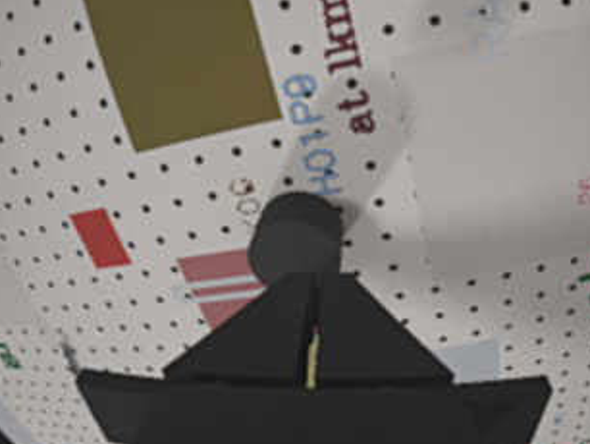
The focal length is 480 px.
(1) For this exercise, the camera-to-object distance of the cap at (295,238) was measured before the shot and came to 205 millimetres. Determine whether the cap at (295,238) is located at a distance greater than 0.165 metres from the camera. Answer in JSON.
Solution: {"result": true}
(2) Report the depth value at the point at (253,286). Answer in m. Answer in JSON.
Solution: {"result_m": 0.258}
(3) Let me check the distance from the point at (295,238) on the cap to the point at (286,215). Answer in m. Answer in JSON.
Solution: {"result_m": 0.011}
